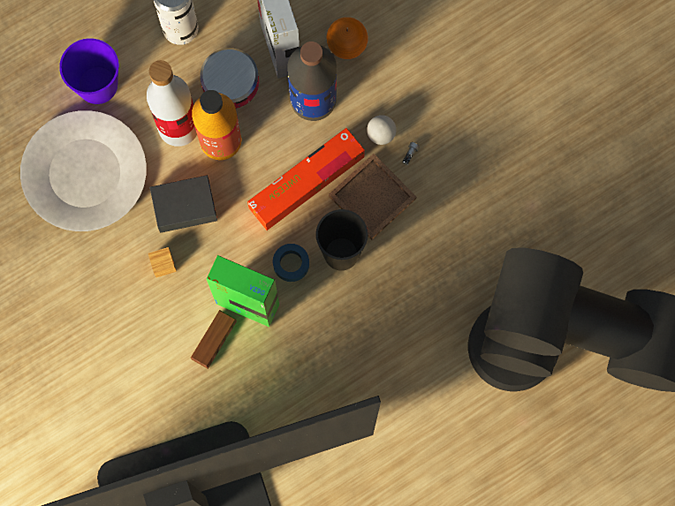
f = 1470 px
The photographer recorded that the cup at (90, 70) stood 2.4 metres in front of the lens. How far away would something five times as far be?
12 metres
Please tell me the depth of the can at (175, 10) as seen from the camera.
about 2.28 metres
